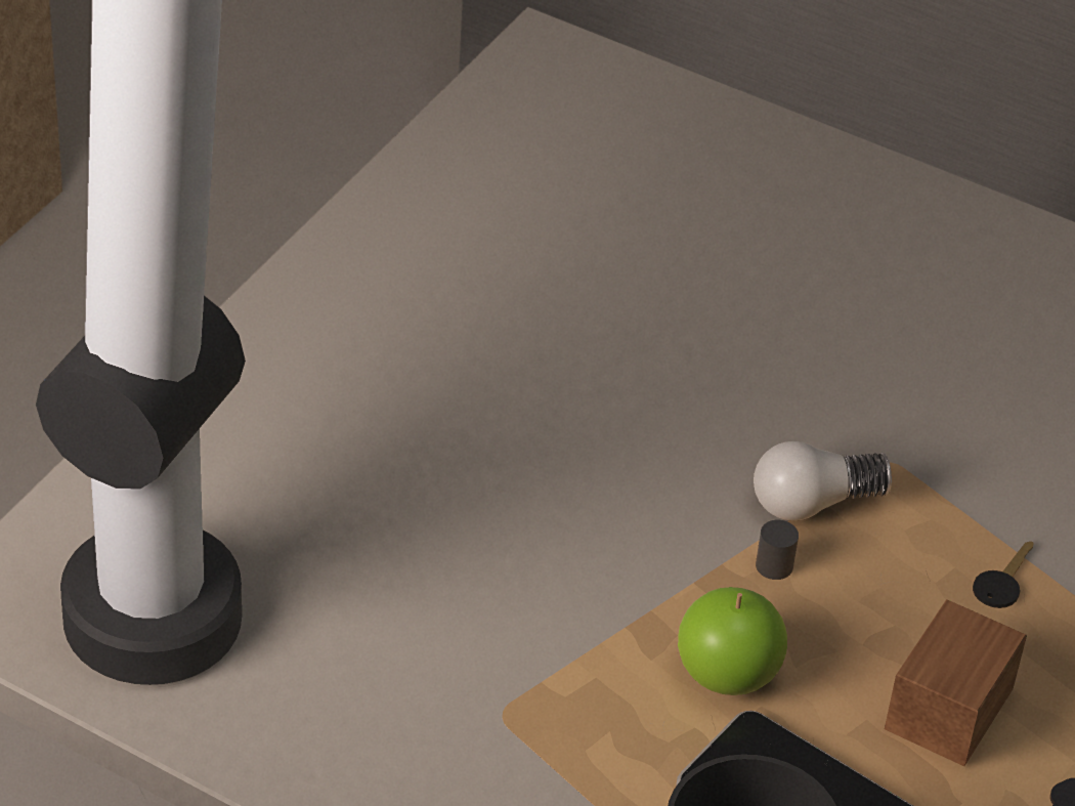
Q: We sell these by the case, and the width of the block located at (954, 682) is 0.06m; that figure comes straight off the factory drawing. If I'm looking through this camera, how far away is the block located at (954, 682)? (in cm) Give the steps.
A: Physical span ≈ 6.0 cm (as stated)
Edge pixels: (906, 659), (1003, 704)
Span in pixels = √((1003 - 906)² + (704 - 659)²) = 107 px
Focal length ≈ 2980 px
Depth = focal length · physical span / span in pixels = 2980 · 6.0 / 107 = 167.1 cm
